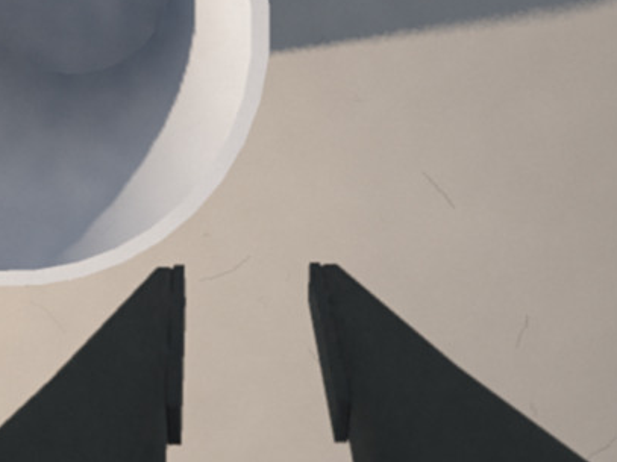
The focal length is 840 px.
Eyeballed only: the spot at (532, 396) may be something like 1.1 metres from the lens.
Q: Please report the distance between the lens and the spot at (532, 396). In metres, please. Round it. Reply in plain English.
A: The depth is 0.31 metres.
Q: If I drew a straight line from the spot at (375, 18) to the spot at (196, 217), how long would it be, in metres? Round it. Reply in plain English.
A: They're about 0.08 metres apart.
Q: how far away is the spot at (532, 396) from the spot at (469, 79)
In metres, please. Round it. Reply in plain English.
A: Estimated: 0.12 metres.
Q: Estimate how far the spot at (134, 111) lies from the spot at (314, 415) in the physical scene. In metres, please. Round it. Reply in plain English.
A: My estimate is 0.15 metres.
